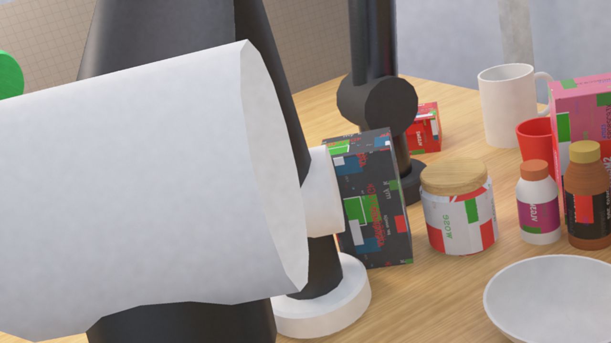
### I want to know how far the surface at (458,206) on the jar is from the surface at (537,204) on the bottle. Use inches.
Taking depth into account, the surface at (458,206) on the jar and the surface at (537,204) on the bottle are 3.5 in apart.

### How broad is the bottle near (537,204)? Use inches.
In reality, the bottle near (537,204) is 1.8 in wide.

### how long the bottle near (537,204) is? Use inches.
The overall length of the bottle near (537,204) works out to 3.9 in.

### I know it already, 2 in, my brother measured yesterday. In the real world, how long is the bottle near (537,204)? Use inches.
The true length of the bottle near (537,204), not its pixel size, is 2 in.

